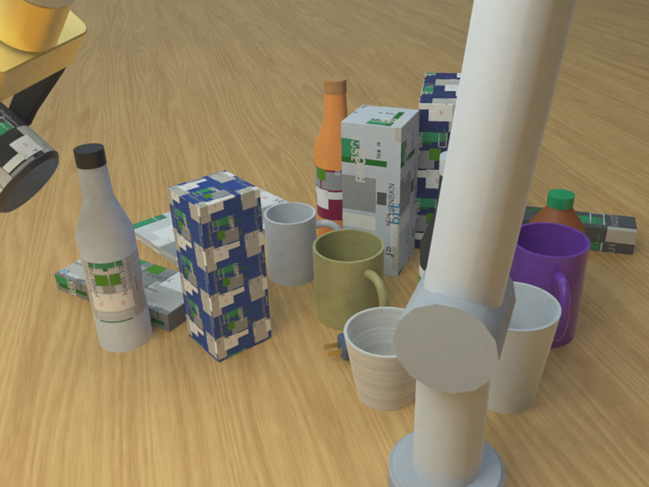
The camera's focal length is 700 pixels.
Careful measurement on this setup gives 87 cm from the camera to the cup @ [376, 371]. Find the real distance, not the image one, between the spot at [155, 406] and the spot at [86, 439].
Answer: 9.6 cm
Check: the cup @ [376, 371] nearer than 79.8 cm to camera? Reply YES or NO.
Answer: NO
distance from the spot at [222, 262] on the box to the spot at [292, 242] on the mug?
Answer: 22.4 cm
